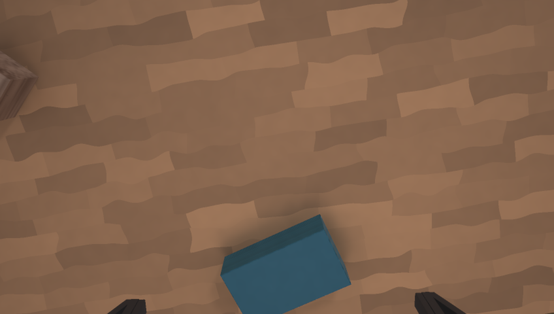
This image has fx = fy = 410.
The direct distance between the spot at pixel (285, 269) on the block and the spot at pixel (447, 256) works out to 112 millimeters.
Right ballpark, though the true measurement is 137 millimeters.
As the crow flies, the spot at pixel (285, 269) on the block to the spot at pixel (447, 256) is 137 millimeters.
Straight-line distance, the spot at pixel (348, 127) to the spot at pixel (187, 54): 130 millimeters.
